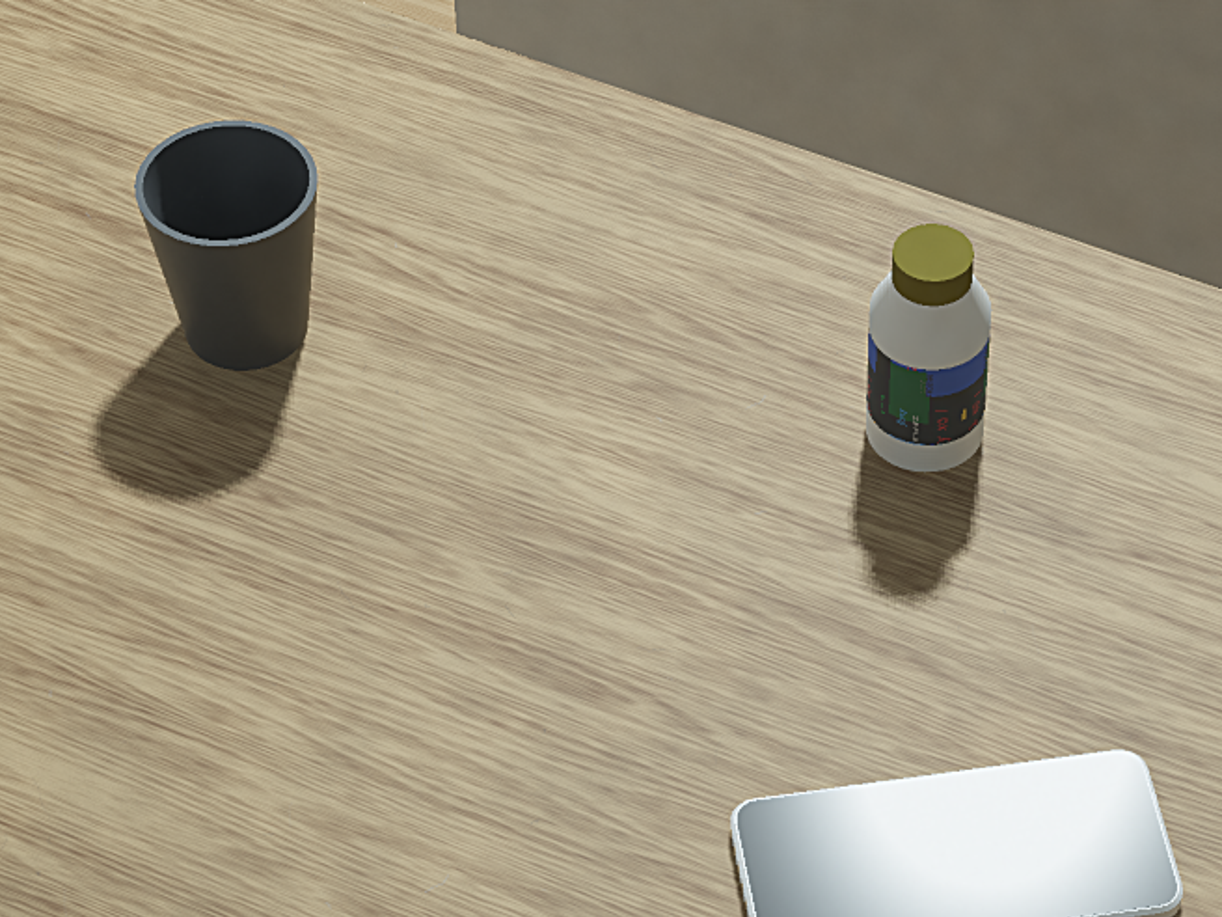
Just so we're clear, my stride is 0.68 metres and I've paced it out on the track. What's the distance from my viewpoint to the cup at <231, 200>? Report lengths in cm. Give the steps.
Physical size ≈ 6.0 cm
Edges: (163, 269), (313, 218)
Size in the image = √((313 - 163)² + (269 - 218)²) = 158 px
Focal length ≈ 3920 px
Depth = focal length × physical size / size in the image = 3920 × 6.0 / 158 = 148.9 cm
